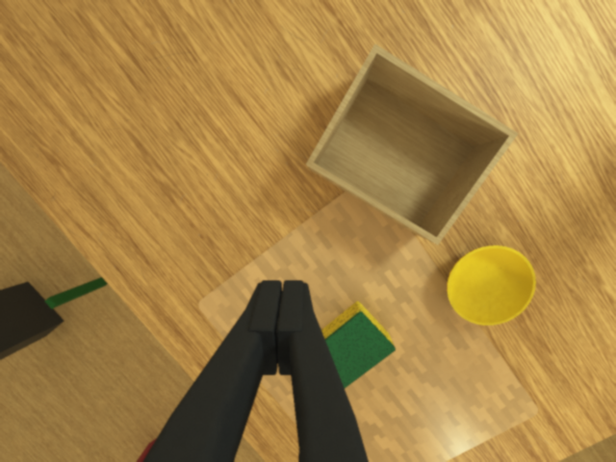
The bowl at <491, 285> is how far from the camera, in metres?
0.311
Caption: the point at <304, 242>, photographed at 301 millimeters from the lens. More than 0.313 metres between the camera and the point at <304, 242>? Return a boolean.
False
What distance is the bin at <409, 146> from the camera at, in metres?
0.274
